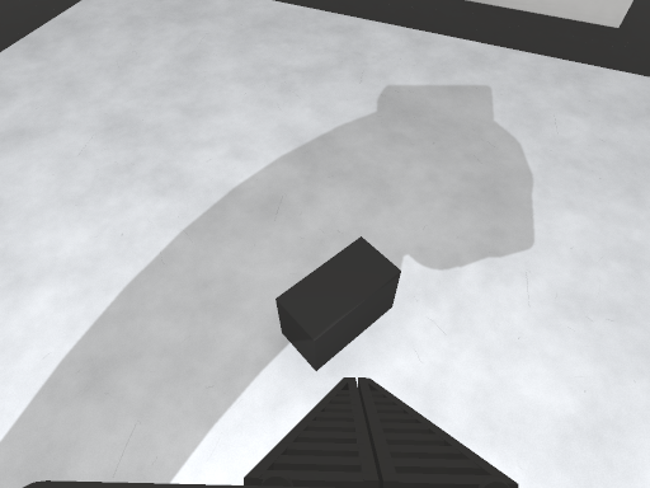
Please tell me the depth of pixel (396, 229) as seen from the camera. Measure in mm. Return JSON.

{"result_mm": 414}

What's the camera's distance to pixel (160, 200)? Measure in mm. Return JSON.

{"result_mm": 436}

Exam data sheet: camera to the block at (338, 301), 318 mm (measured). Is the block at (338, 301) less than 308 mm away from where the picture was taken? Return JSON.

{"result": false}

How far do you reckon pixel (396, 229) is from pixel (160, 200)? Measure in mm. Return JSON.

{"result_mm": 243}

